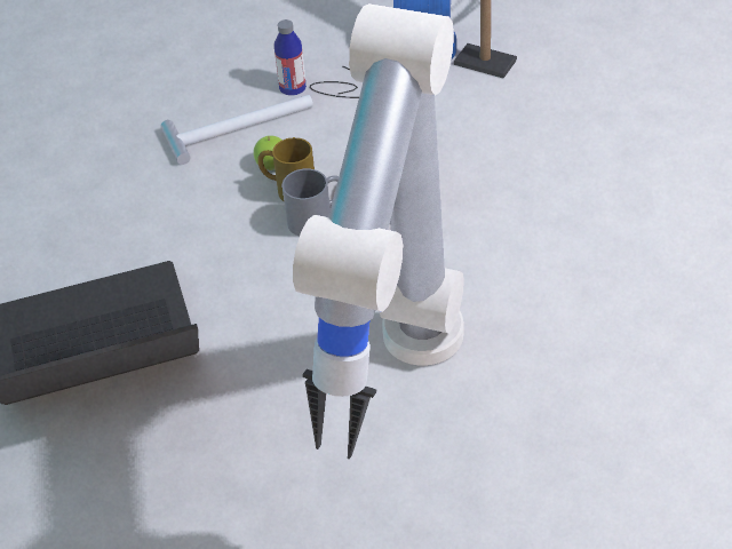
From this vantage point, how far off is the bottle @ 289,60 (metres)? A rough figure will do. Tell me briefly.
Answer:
Around 2.6 m.
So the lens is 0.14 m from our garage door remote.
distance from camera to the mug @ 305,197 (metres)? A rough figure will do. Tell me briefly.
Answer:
I'd estimate 2.4 m.
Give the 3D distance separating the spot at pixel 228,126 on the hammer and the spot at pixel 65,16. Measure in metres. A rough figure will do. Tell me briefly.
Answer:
Somewhere around 0.6 m.
